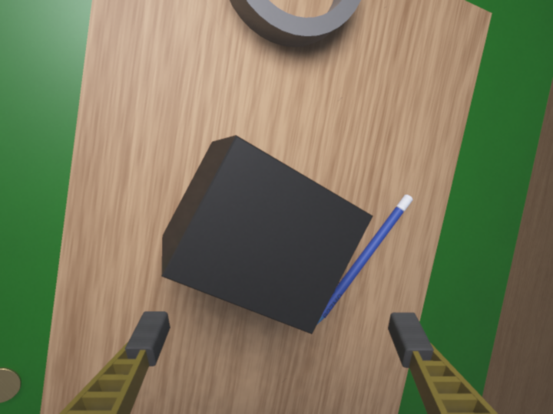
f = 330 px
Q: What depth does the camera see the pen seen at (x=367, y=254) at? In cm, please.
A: 28.4 centimetres
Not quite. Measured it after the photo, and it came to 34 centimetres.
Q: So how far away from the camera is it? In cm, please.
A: 34 centimetres
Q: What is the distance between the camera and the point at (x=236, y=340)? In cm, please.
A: 31.8 centimetres
